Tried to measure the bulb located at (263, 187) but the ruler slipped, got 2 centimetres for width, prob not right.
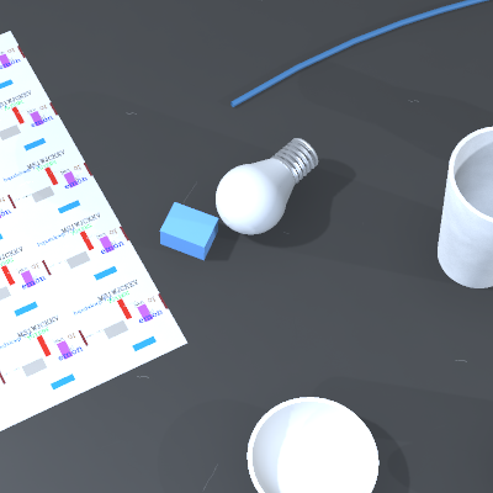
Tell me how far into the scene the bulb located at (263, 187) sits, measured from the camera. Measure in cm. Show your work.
Real size ≈ 3.8 cm
Opposite edges: (257, 163), (282, 213)
Size in the image = √((282 − 257)² + (213 − 163)²) = 56 px
Focal length ≈ 1290 px
Depth = focal length × real size ÷ size in the image = 1290 × 3.8 ÷ 56 = 87.5 cm
